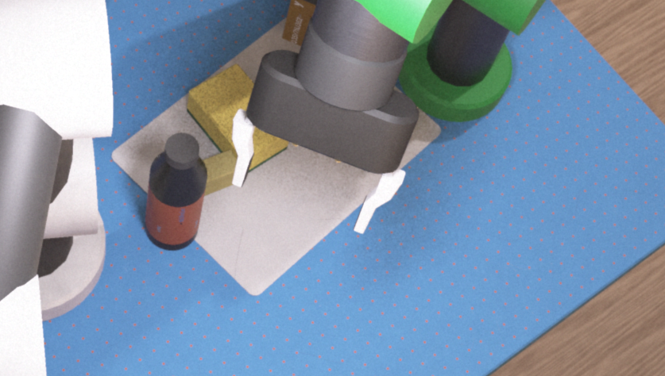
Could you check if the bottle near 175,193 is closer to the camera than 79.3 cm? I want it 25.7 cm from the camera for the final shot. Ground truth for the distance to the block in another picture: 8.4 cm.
No
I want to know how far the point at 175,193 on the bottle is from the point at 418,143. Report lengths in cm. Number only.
31.3
